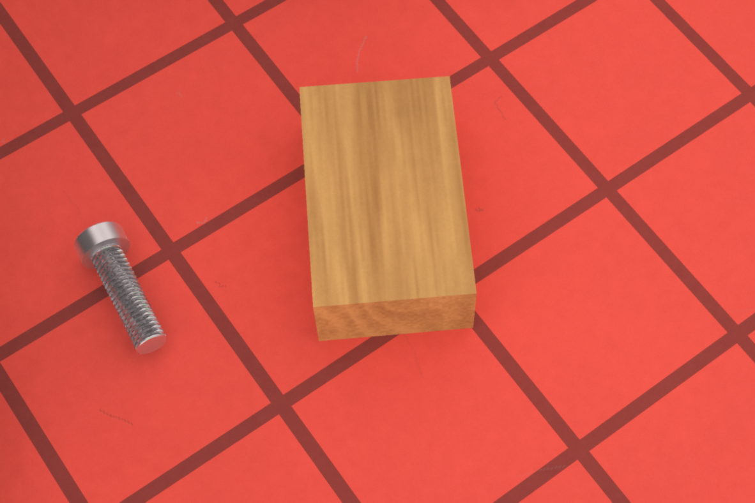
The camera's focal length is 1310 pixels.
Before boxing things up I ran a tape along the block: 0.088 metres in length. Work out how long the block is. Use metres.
0.088

